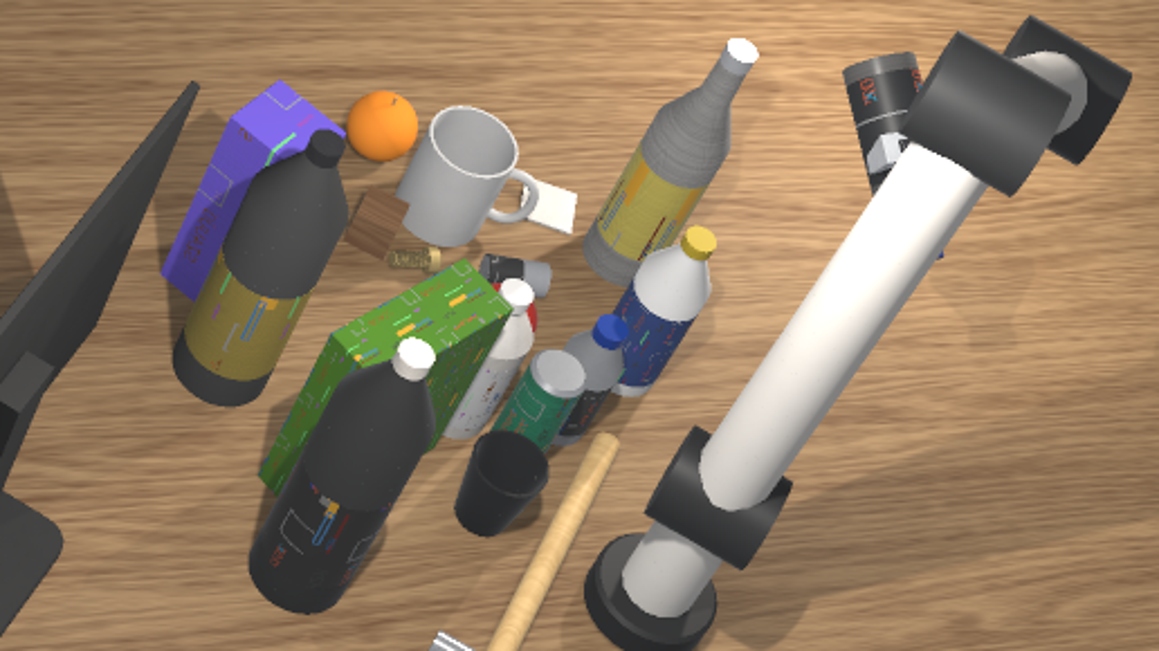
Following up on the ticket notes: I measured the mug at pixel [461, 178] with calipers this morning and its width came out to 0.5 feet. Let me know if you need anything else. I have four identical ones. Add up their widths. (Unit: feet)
2 feet.
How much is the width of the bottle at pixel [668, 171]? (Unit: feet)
Roughly 0.3 feet.
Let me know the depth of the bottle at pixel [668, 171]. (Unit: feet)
Roughly 13.5 feet.
